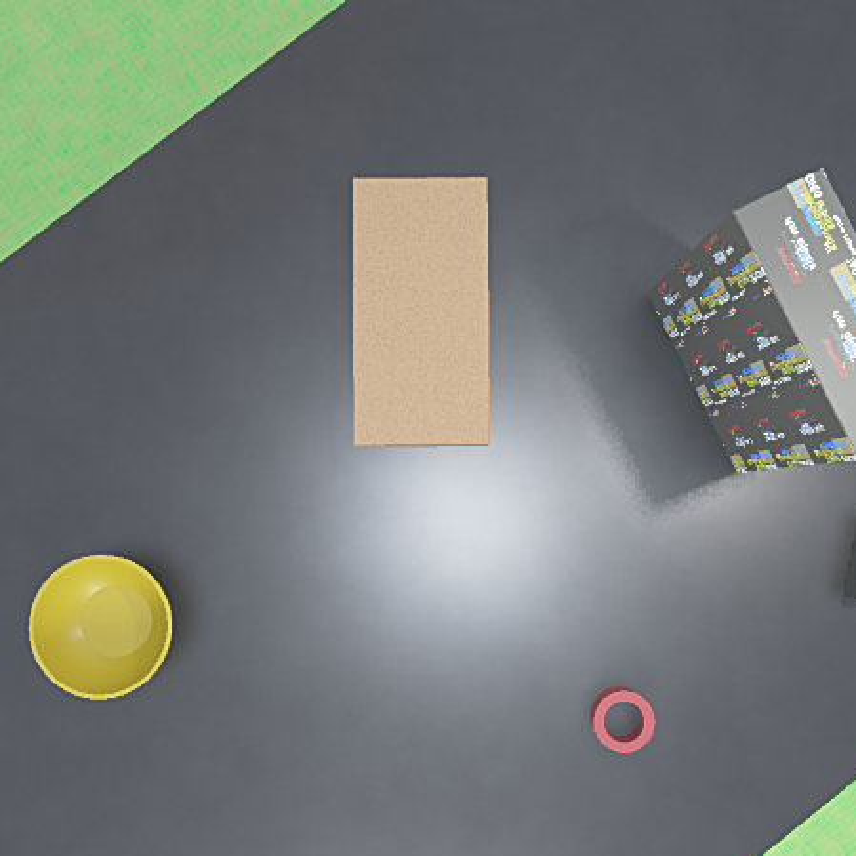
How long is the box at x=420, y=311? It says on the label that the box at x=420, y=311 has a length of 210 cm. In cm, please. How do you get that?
210 cm can't be right, so I'll go by the picture.
Distance from the camera: about 71.8 cm
Edges: (421, 178), (421, 445)
Size in pixels = 445 - 178 = 267 px
Focal length: about 910 px
Real size = distance from the camera * size in pixels / focal length = 71.8 * 267 / 910 = 21.1 cm
